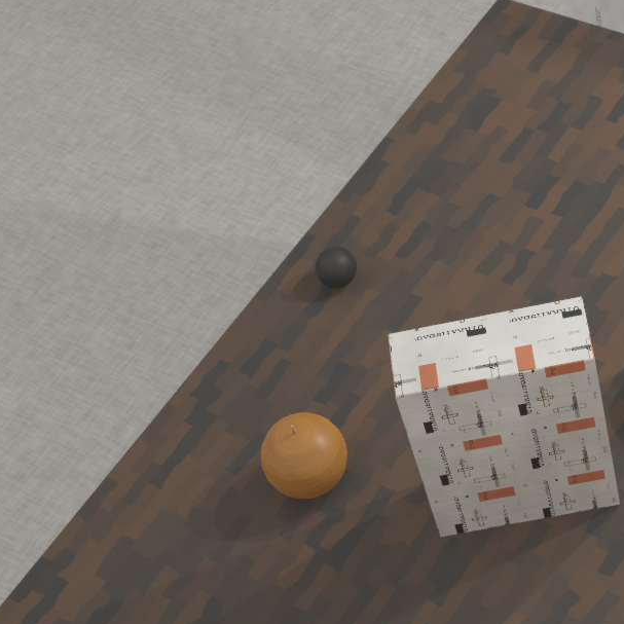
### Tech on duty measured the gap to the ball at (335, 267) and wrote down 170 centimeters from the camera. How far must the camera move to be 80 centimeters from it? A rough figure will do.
That would be 90 centimeters.

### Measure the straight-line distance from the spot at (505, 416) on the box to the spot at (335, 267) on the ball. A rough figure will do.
It comes to 34 centimeters.

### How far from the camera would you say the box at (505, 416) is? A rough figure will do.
It's 140 centimeters away.

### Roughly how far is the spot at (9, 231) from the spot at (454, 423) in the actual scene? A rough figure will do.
158 centimeters

